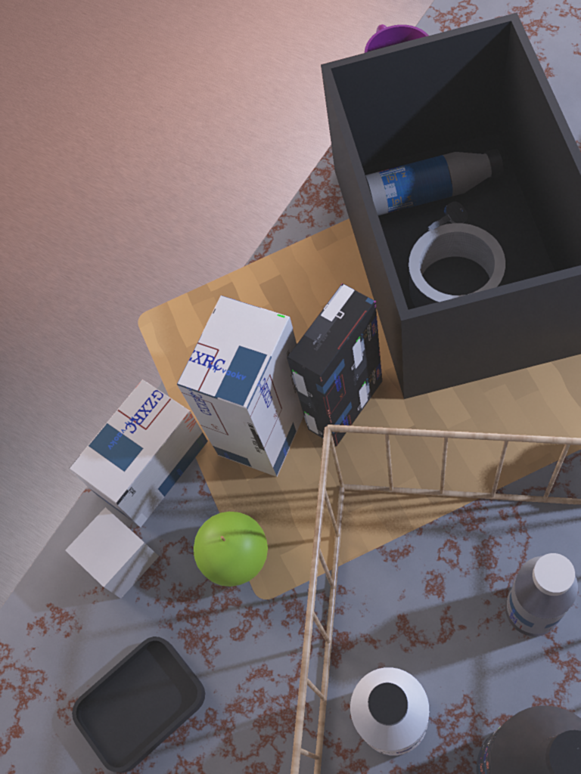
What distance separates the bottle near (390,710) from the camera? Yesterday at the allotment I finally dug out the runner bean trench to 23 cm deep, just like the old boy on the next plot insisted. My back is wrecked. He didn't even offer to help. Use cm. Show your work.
Physical span ≈ 6.4 cm
Edges: (360, 680), (421, 740)
Span in pixels = √((421 − 360)² + (740 − 680)²) = 86 px
Focal length ≈ 910 px
Depth = focal length × physical span / span in pixels = 910 × 6.4 / 86 = 67.7 cm
